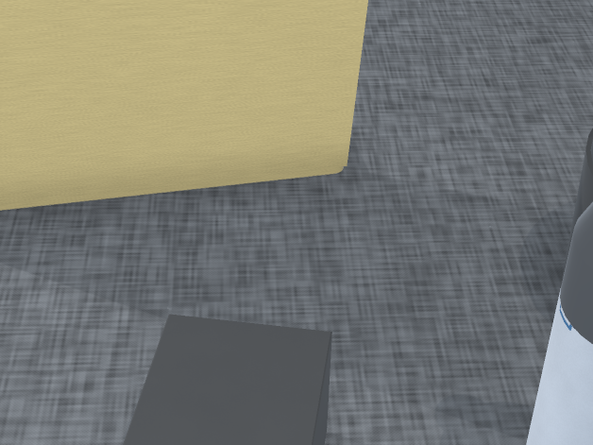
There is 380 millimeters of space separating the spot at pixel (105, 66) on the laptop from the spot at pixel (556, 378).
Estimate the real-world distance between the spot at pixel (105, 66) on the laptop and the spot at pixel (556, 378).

380 millimeters

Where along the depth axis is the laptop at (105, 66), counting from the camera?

737 millimeters

